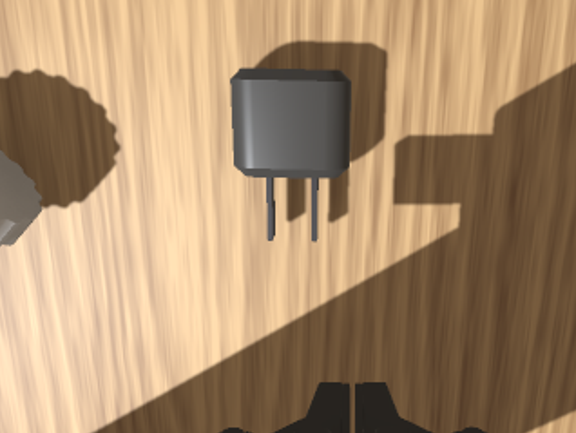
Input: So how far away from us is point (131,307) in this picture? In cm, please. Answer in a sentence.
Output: It's 19 centimeters away.
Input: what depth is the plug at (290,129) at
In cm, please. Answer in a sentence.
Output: That's 15 centimeters.
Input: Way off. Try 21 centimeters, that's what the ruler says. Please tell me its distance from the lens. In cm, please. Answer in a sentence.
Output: The camera is 21 centimeters from the plug at (290,129).
